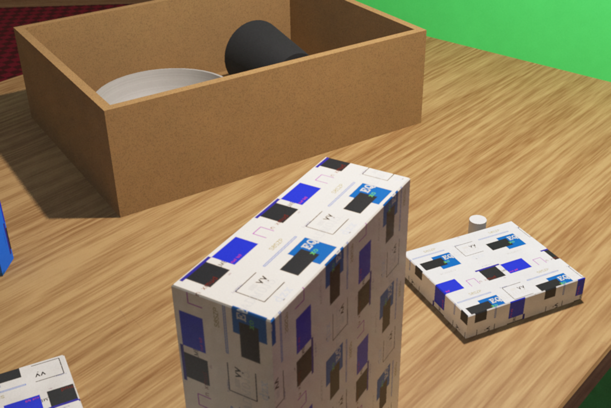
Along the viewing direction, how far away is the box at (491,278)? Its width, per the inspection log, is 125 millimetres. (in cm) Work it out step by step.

Physical size: about 12.5 cm (from the question)
Edges: (426, 298), (554, 254)
Size in the image = sqrt((554 - 426)^2 + (298 - 254)^2) = 135 px
Focal length: about 830 px
Depth = focal length * physical size / size in the image = 830 * 12.5 / 135 = 76.9 cm
